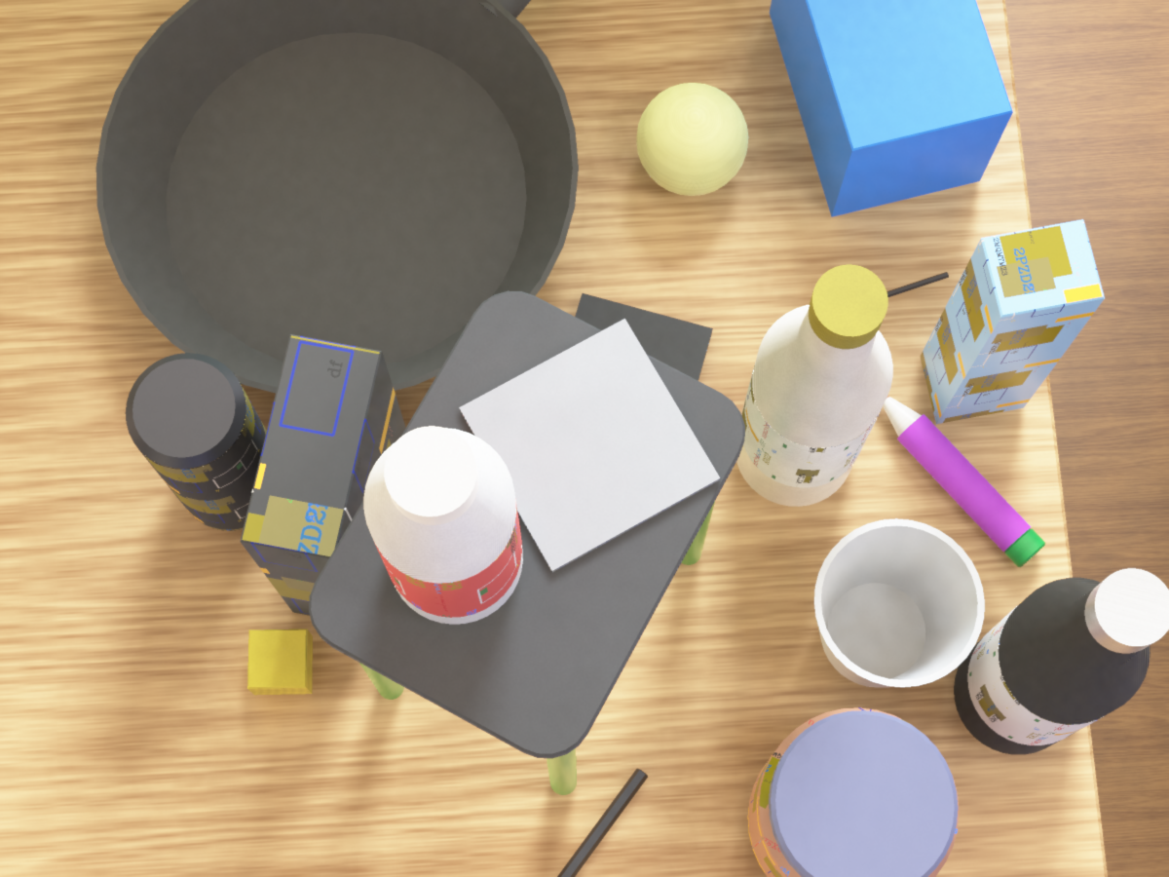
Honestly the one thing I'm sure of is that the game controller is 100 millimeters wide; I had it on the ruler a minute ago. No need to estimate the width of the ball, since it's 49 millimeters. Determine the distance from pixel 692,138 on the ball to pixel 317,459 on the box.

~245 millimeters.

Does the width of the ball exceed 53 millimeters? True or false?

False.

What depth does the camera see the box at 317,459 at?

~784 millimeters.

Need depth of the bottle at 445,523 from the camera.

~614 millimeters.

